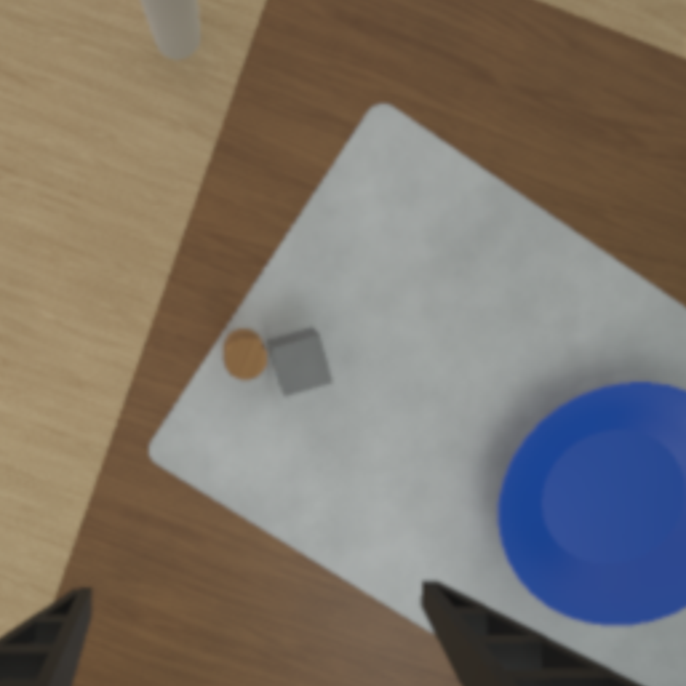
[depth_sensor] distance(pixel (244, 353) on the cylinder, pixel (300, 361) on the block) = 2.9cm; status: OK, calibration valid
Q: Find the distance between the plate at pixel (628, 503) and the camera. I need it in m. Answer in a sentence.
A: The depth is 0.41 m.
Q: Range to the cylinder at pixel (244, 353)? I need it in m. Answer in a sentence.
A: The depth is 0.327 m.
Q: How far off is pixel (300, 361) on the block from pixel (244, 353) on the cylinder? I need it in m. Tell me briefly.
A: Straight line: 0.029 m.
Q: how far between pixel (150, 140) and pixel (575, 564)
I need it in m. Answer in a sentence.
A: It comes to 0.784 m.
